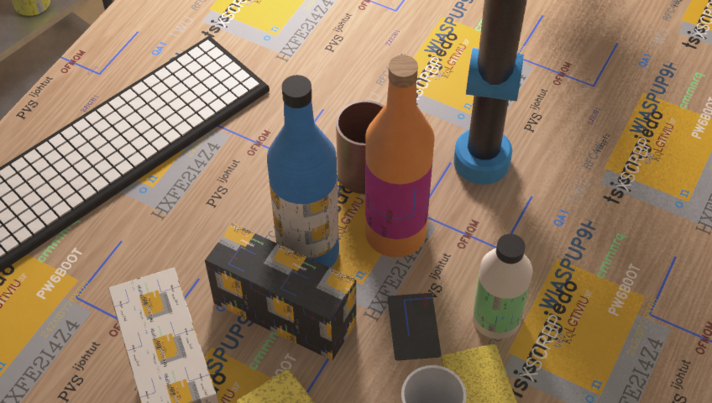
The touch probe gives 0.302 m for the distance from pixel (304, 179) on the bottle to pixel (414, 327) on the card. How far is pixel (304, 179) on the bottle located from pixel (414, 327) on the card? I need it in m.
0.302 m.
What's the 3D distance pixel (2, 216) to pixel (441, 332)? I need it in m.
0.707 m.
